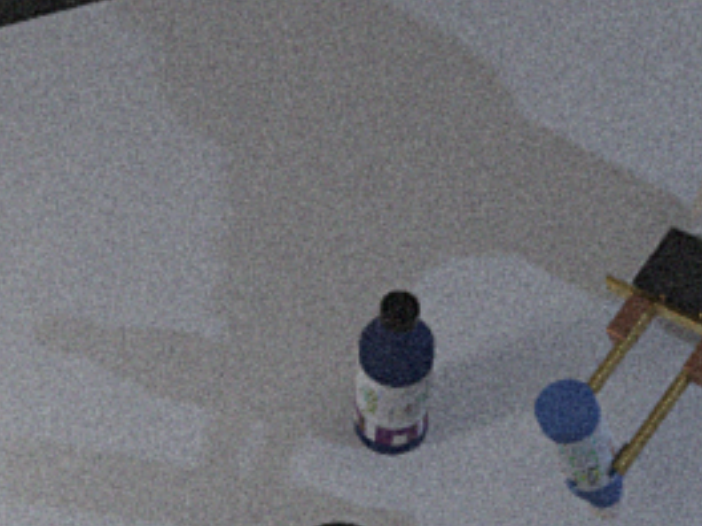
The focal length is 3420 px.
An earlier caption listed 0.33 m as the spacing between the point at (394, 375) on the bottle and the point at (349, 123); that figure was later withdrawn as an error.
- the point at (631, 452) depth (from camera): 2.42 m
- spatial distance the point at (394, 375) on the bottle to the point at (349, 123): 0.34 m
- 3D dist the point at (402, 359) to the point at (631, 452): 0.21 m
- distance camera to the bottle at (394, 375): 2.55 m
